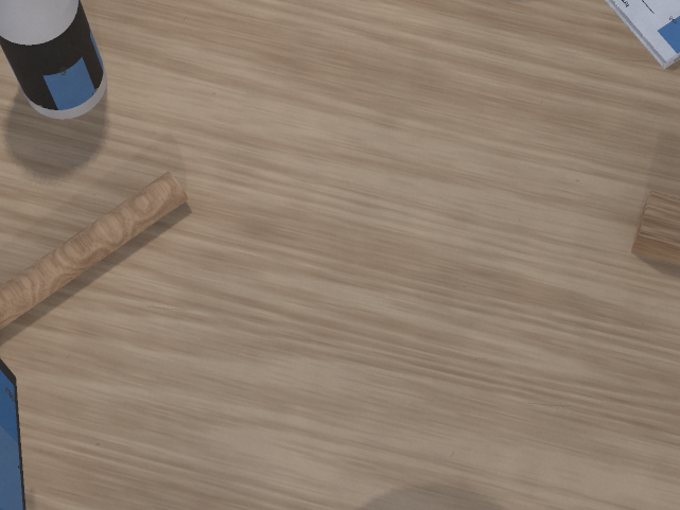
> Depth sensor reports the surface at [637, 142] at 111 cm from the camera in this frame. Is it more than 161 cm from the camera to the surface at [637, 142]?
no
